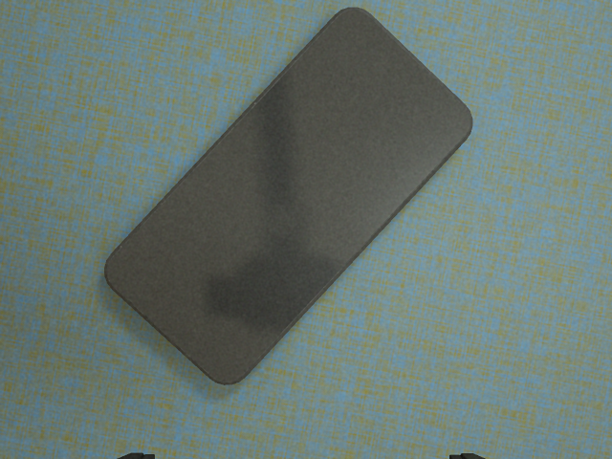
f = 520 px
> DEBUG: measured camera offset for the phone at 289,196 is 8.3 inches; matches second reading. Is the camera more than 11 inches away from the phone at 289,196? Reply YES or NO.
NO
